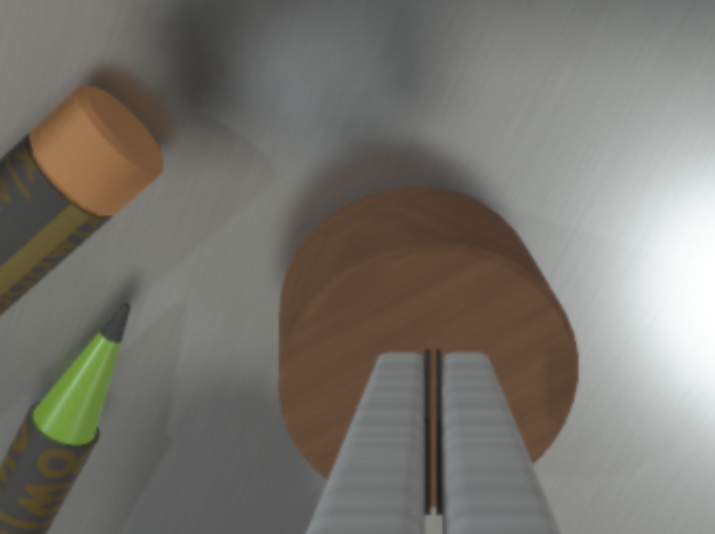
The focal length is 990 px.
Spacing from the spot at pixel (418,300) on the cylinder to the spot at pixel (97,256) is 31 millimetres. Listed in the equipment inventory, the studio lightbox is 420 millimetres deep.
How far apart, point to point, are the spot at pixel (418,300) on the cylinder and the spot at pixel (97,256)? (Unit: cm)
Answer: 3.1 cm.
